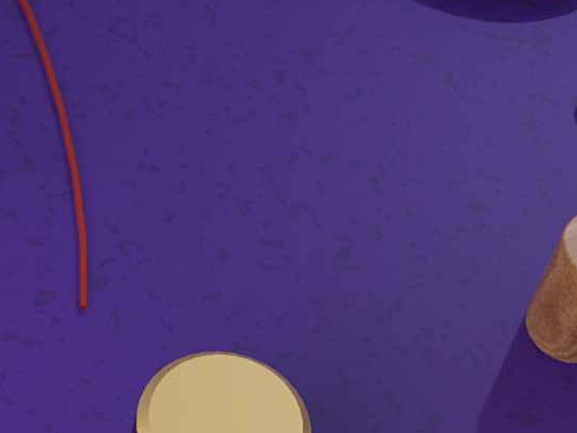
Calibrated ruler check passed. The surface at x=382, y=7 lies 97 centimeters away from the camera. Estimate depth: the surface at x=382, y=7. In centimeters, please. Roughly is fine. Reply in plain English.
You said it's 97 centimeters.

